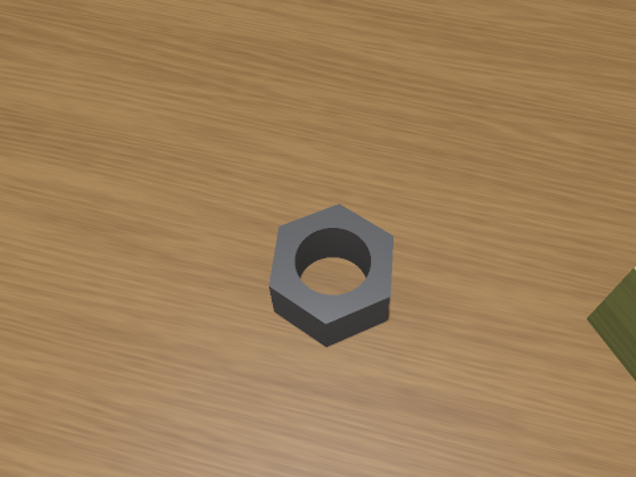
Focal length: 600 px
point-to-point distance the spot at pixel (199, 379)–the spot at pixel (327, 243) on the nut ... 62 mm.
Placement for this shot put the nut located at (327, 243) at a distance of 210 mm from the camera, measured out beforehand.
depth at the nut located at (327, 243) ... 210 mm.
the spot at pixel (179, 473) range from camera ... 182 mm.
